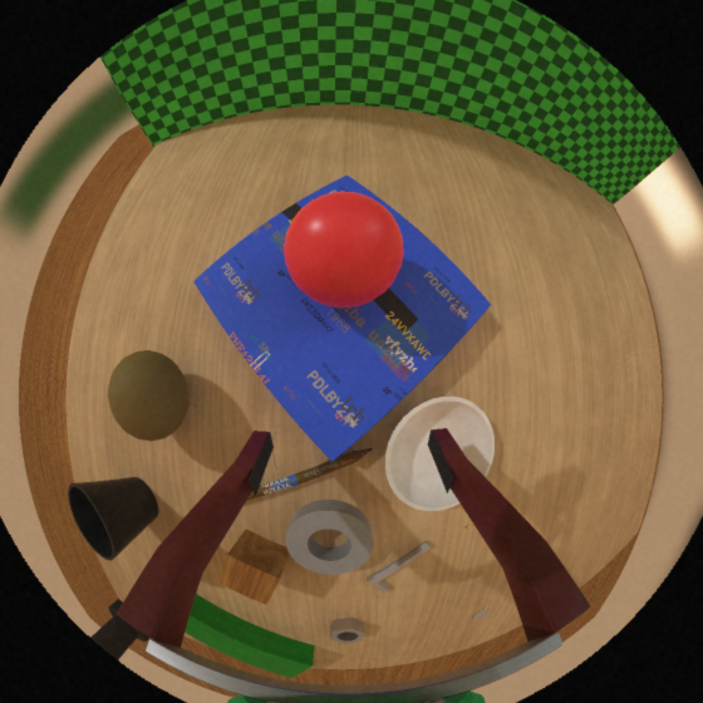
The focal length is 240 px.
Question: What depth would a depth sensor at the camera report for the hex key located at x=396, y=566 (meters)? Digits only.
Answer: 0.141

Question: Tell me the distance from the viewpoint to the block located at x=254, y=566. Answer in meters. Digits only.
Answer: 0.109

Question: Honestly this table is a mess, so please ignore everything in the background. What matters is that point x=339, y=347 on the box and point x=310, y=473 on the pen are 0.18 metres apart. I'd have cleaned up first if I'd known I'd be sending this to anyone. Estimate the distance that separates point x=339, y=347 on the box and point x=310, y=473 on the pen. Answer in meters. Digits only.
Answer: 0.18

